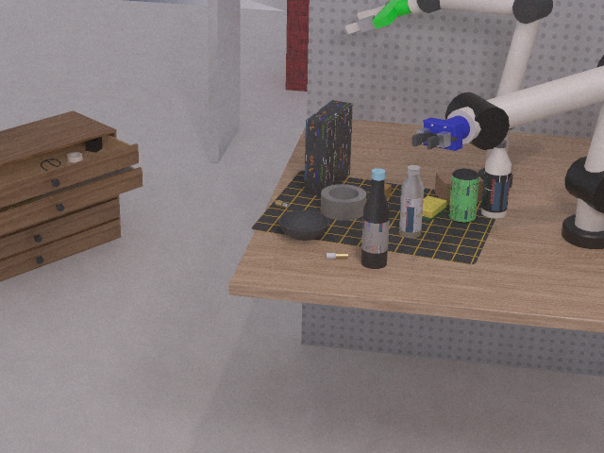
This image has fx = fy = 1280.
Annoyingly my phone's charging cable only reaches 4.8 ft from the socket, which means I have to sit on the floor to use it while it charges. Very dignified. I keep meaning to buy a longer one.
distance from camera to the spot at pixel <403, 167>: 11.4 ft.
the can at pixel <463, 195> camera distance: 10.2 ft.
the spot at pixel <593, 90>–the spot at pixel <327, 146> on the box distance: 2.3 ft.
